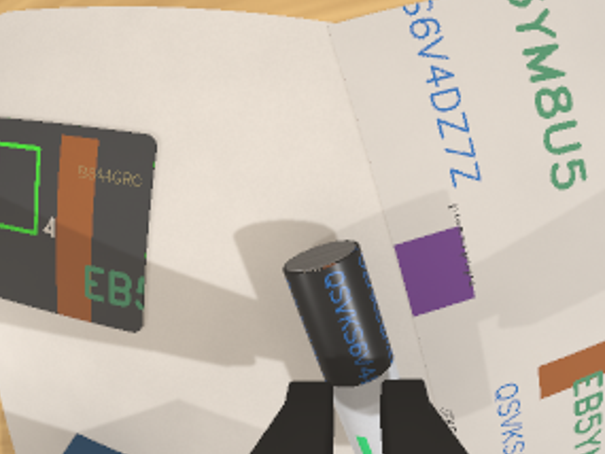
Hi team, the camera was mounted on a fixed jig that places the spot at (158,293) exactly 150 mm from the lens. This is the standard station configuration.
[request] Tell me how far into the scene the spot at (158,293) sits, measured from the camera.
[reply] 150 mm
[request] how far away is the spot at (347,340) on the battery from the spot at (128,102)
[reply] around 99 mm
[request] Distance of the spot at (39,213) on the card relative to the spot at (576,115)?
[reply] around 185 mm
